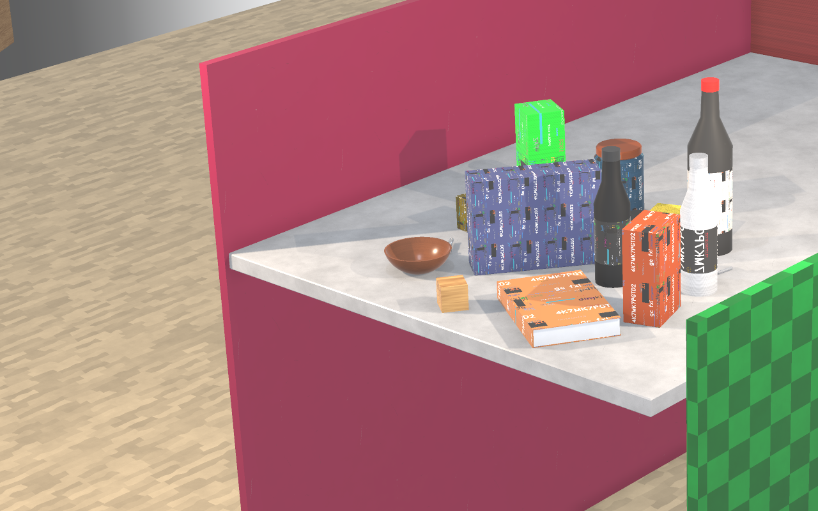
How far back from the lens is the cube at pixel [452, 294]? 331 centimetres
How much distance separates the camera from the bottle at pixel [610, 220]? 334 centimetres
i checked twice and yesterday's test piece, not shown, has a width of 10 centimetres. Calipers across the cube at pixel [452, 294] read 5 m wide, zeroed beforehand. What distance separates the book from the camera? 323 centimetres
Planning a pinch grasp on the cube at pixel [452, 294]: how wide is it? Roughly 5 centimetres. The 5 m figure must have the wrong number or unit.
